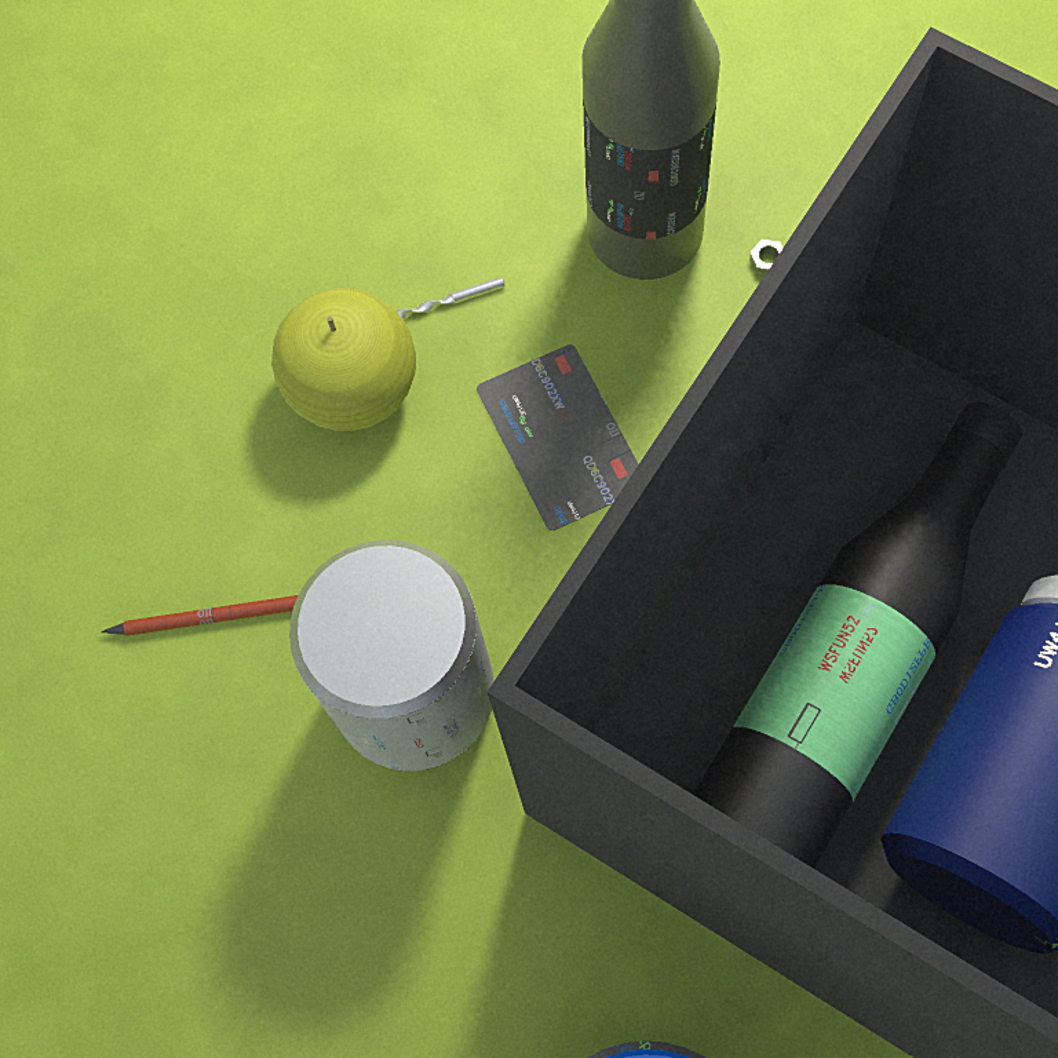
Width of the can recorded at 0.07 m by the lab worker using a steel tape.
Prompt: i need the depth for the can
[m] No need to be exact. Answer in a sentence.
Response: It's 0.62 m away.

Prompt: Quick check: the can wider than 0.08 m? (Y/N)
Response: N.

